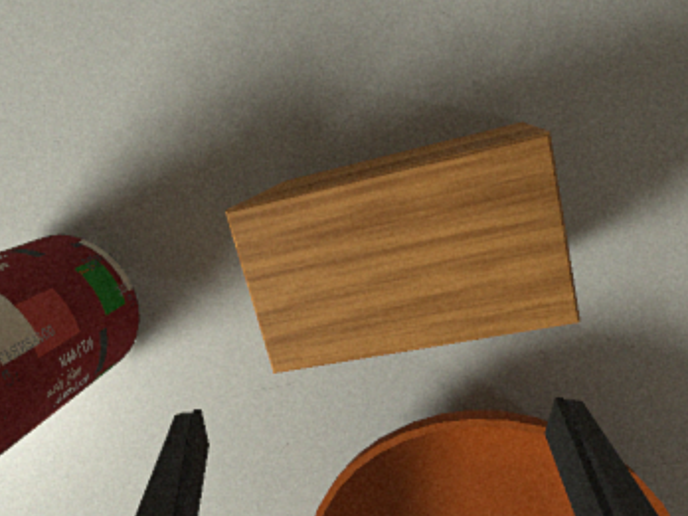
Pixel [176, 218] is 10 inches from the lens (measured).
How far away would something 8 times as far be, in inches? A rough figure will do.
80 inches
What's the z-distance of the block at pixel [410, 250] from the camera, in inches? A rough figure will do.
around 7 inches
